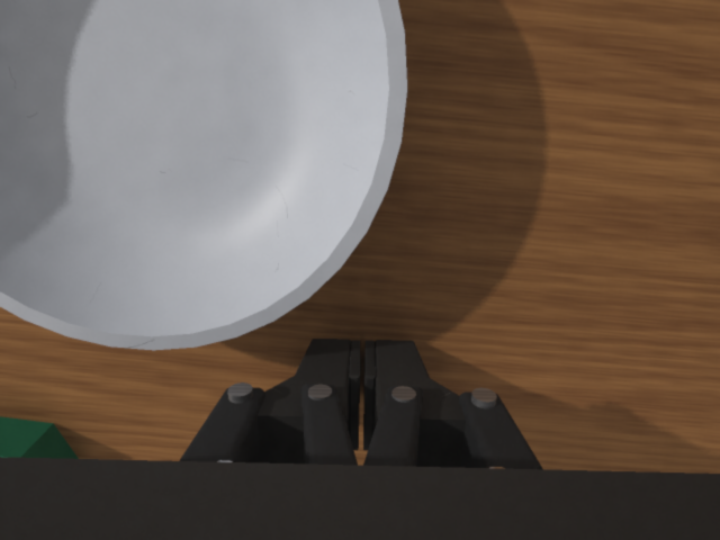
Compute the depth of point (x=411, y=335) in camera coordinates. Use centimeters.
11.8
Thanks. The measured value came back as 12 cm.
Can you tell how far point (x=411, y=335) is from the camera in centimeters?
12
